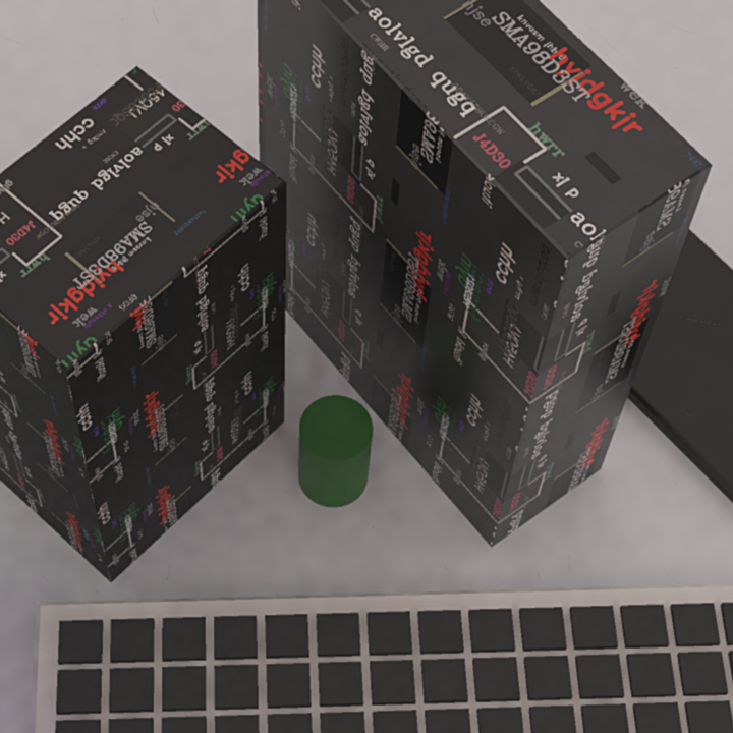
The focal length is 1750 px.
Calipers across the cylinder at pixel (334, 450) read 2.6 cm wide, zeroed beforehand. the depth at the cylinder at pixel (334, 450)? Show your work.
Real span ≈ 2.6 cm (your figure)
Edges: (298, 450), (369, 452)
Span in the image = √((369 - 298)² + (452 - 450)²) = 71 px
Distance from the camera = focal length · real span / span in the image = 1750 · 2.6 / 71 = 64.1 cm
